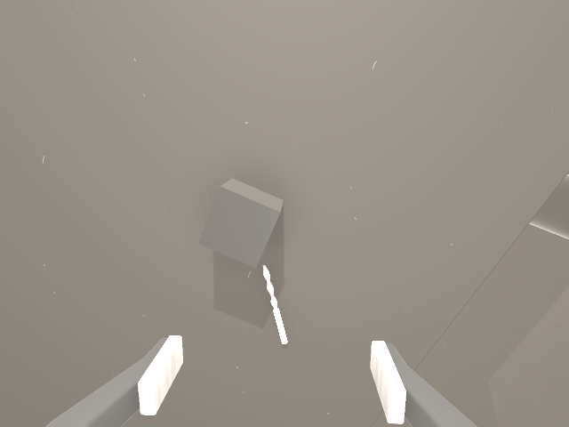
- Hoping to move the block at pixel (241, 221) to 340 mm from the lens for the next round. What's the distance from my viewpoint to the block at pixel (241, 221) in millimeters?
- 263 mm.
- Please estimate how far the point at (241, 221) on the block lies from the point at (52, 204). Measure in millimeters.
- 186 mm.
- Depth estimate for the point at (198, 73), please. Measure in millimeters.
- 287 mm.
